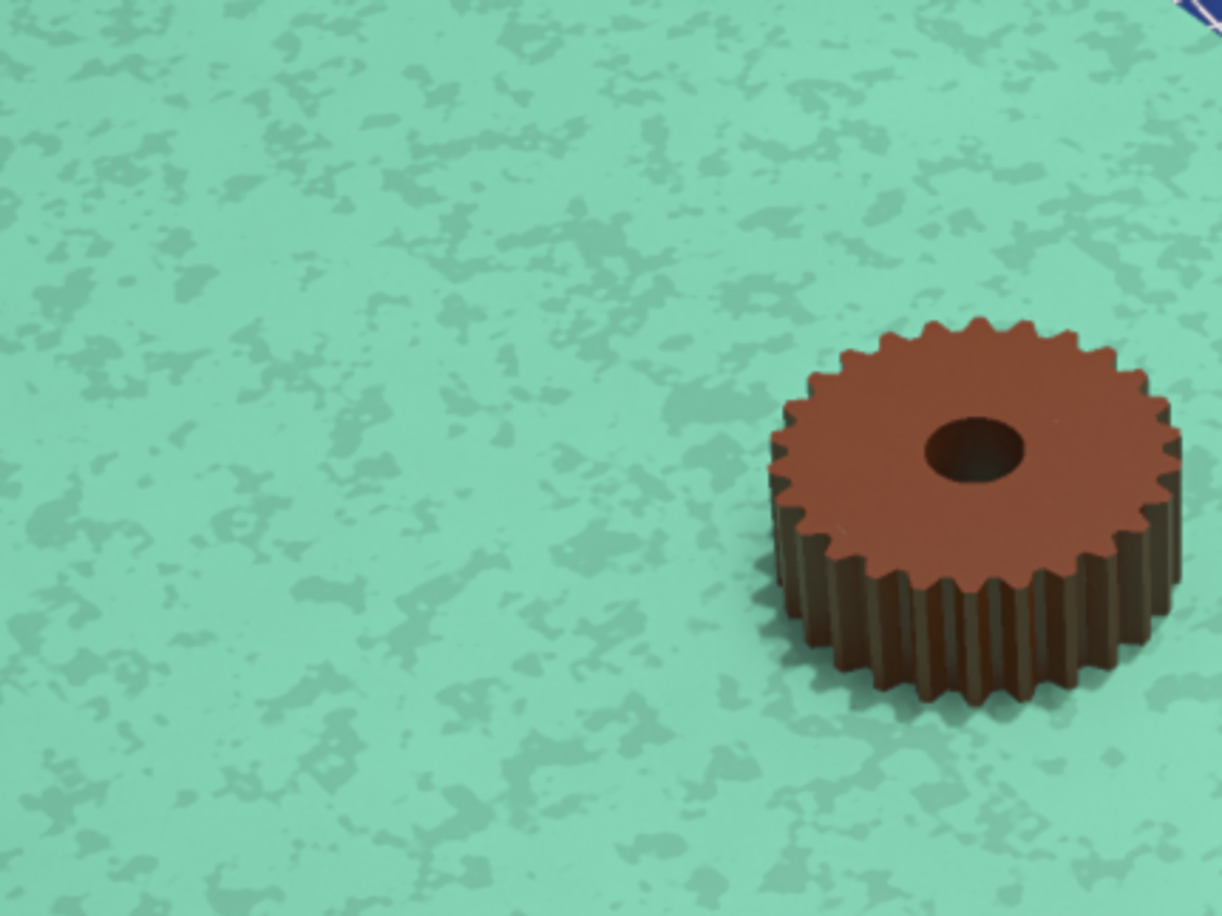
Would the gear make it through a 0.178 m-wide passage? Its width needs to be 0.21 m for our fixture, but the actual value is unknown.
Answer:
Yep.
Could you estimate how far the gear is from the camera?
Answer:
0.656 m.
